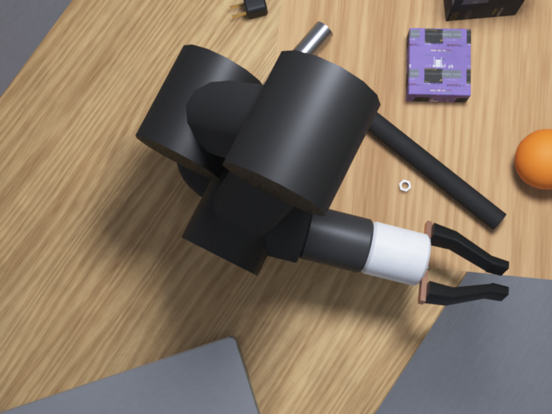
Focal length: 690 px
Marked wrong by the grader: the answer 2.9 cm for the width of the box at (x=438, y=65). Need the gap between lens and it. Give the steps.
Real size ~ 7.7 cm
Opposite edges: (406, 64), (470, 65)
Size in pixels = sqrt((470 - 406)**2 + (65 - 64)**2) = 64 px
Distance from the camera = focal length * real size / size in pixels = 690 * 7.7 / 64 = 83.0 cm
